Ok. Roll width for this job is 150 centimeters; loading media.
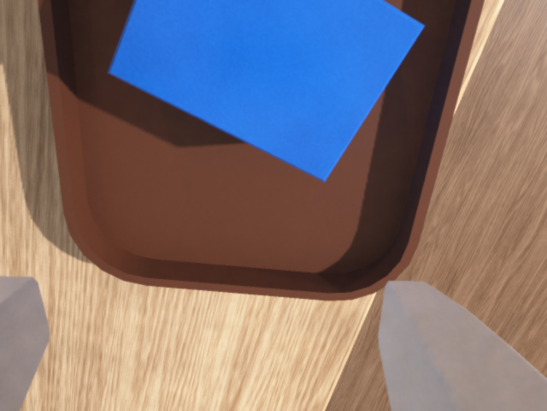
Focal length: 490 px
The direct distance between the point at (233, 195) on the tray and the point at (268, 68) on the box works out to 7 centimeters.
